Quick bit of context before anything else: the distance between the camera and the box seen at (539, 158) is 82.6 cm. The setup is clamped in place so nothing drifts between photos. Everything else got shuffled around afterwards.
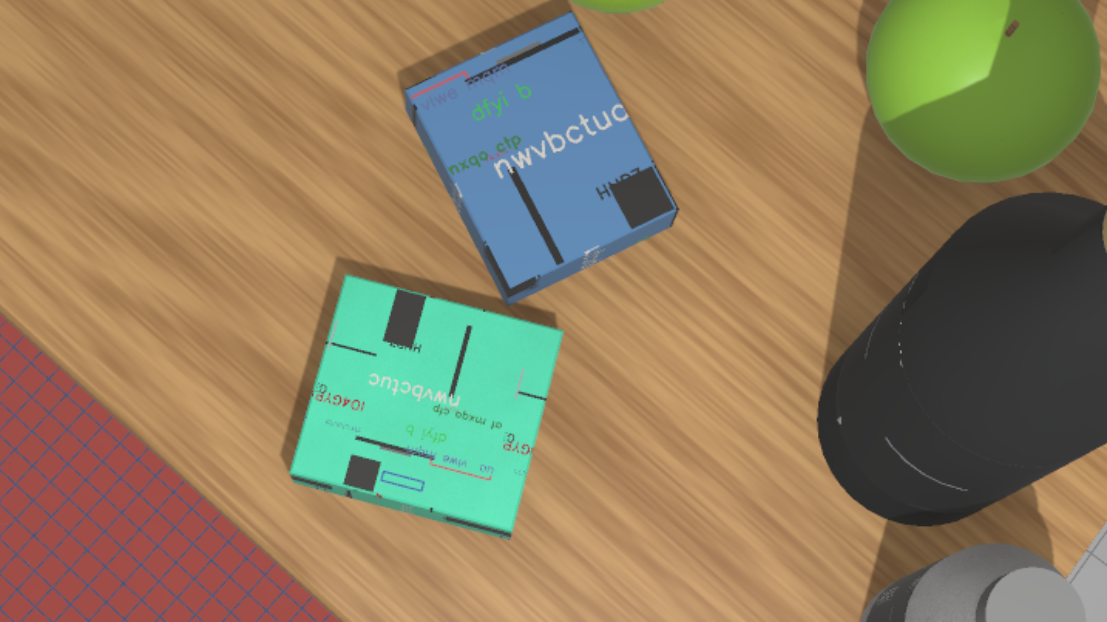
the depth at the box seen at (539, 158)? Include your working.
Distance from the camera = 82.6 cm (your figure)
Answer: 82.6 cm
